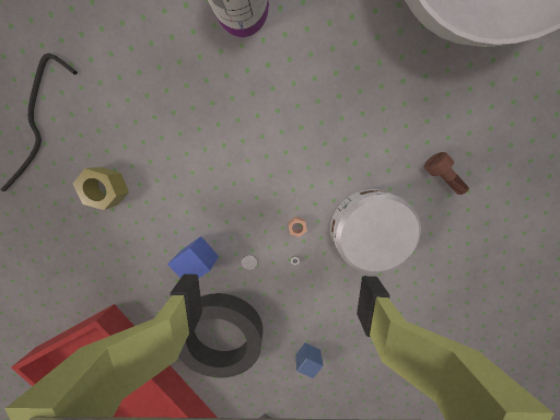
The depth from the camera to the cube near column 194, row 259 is 0.235 m.
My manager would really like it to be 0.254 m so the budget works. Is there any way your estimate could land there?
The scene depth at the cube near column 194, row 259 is 0.235 m.
